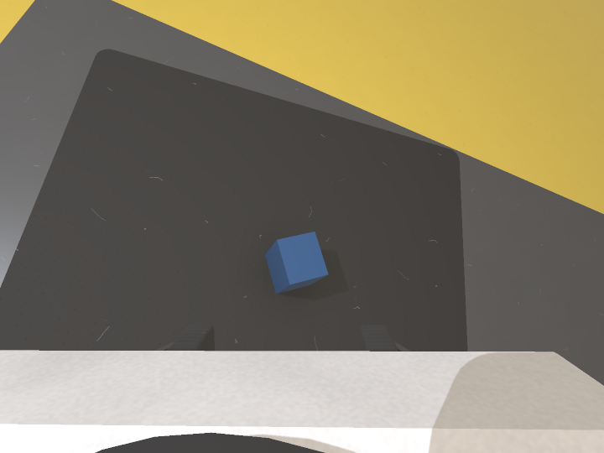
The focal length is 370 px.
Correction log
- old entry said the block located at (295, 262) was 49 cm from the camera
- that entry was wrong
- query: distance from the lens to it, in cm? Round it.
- The camera sees the block located at (295, 262) at a depth of 32 cm.
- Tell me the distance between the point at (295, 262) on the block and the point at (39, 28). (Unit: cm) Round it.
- Going straight from the point at (295, 262) on the block to the point at (39, 28) covers 35 cm.
